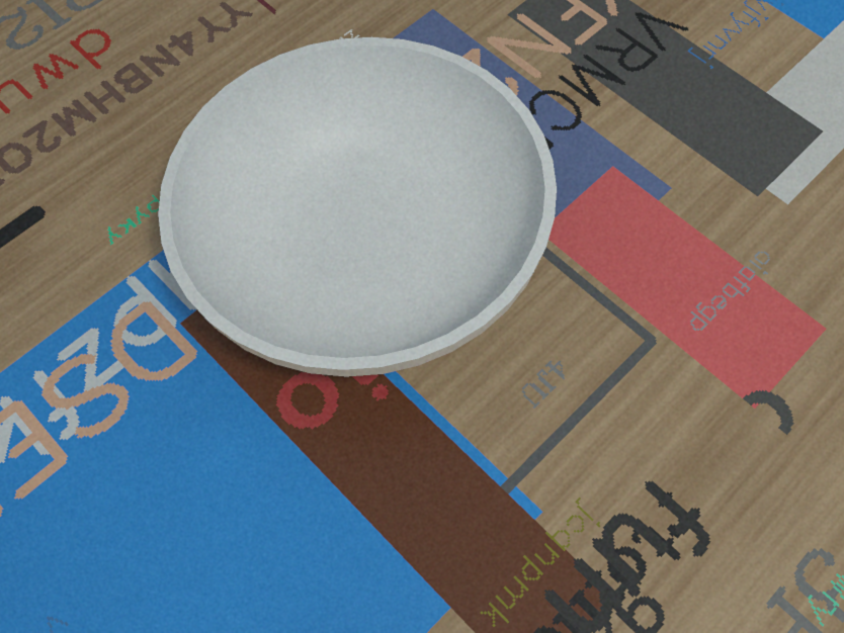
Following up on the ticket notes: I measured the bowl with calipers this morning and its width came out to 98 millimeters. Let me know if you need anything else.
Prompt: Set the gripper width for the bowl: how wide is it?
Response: 98 millimeters

